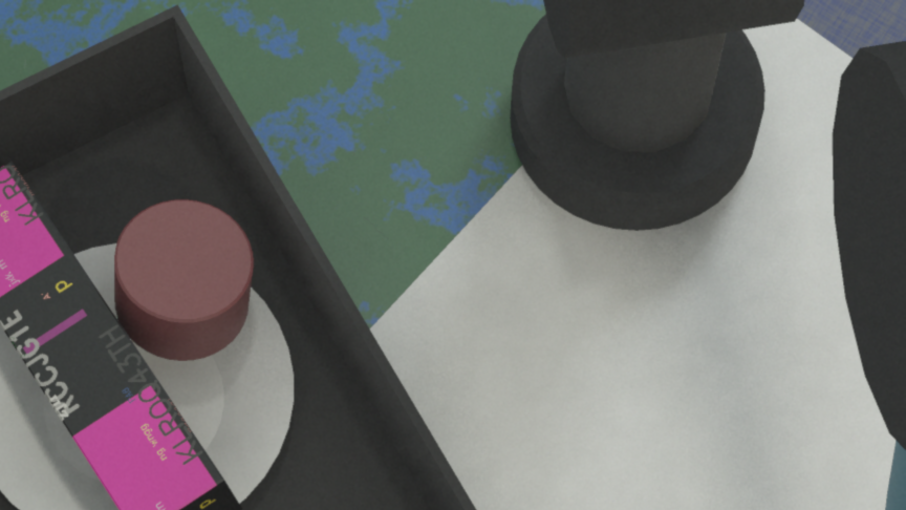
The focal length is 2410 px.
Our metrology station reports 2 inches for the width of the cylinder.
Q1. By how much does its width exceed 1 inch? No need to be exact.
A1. 1 inch.

